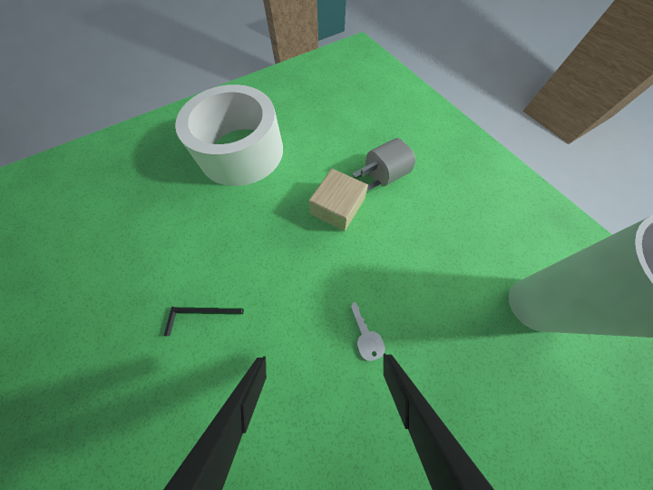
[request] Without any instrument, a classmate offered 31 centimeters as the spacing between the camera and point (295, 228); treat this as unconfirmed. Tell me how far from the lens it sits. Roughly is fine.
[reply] About 24 centimeters
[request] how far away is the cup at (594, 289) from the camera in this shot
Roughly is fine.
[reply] About 14 centimeters
